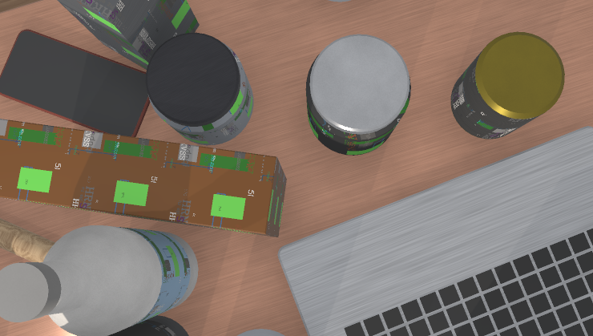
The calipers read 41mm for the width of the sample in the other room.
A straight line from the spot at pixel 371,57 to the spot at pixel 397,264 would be 203mm long.
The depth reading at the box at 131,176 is 485mm.
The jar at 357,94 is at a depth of 532mm.
